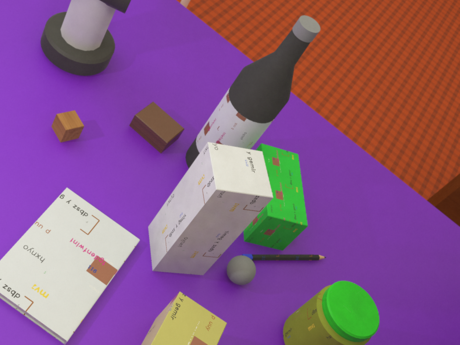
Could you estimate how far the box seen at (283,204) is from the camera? About 94 cm.
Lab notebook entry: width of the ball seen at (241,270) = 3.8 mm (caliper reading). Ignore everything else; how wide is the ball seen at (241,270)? About 3.8 cm, going by the photo. Is 3.8 mm a typo?
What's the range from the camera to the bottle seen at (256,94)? About 87.1 cm.
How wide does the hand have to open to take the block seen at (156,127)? About 6.9 cm.
